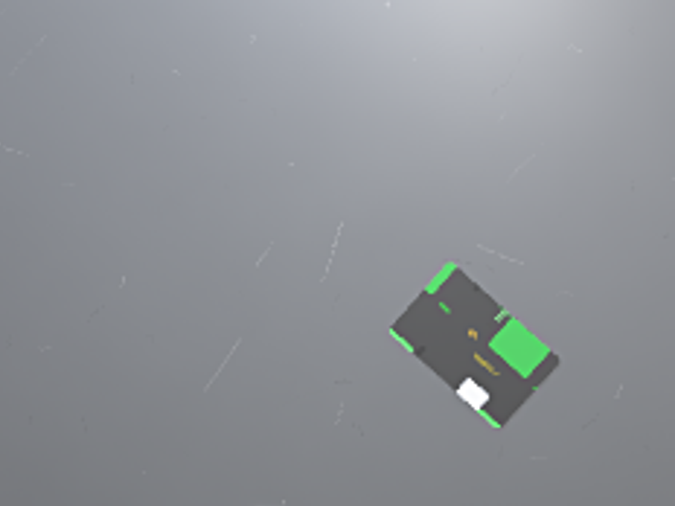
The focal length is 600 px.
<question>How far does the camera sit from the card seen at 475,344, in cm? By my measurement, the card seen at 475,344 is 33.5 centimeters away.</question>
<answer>33.5 centimeters.</answer>
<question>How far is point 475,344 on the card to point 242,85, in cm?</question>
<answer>Roughly 20 centimeters.</answer>
